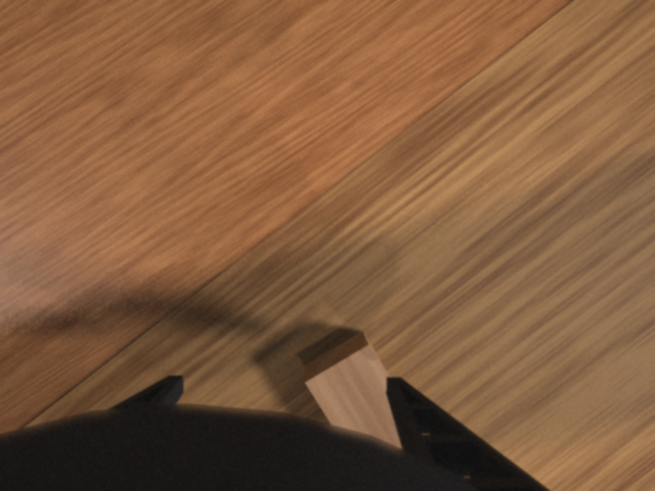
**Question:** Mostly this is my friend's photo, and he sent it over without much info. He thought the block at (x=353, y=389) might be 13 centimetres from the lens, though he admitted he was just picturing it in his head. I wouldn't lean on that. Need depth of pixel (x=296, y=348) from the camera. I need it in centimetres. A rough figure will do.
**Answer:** approx. 17 centimetres

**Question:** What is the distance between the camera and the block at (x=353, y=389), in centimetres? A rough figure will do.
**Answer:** approx. 15 centimetres

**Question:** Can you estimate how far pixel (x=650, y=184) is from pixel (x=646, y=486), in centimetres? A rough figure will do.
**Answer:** approx. 12 centimetres

